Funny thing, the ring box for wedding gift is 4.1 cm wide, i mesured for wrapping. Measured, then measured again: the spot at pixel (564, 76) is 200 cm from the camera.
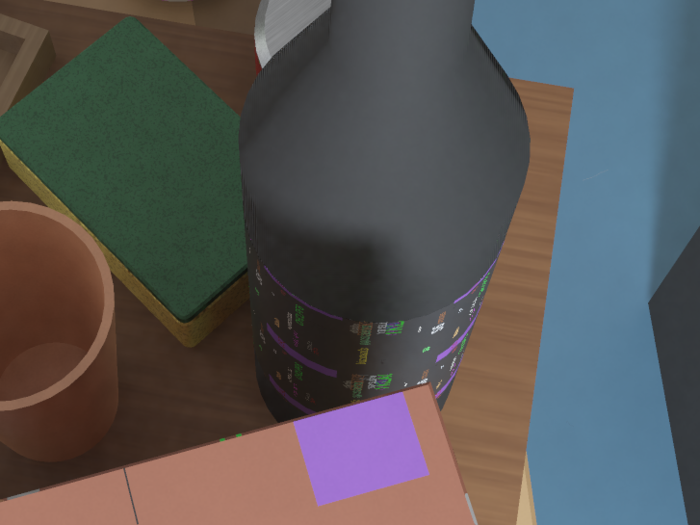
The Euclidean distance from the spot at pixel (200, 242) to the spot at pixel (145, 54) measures 11 cm.
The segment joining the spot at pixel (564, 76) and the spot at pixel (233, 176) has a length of 135.5 cm.
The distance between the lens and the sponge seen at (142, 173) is 71 cm.
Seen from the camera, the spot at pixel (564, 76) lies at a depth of 200 cm.
